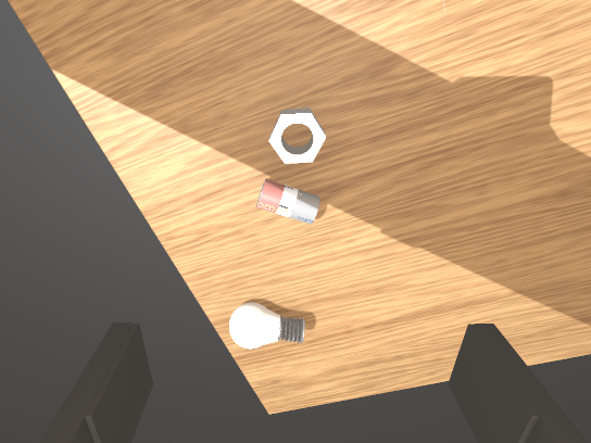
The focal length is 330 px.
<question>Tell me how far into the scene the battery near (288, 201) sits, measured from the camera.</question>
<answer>I'd estimate 27.5 centimeters.</answer>
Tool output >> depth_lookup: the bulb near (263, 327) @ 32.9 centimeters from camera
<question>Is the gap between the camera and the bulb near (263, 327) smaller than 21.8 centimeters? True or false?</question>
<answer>False.</answer>
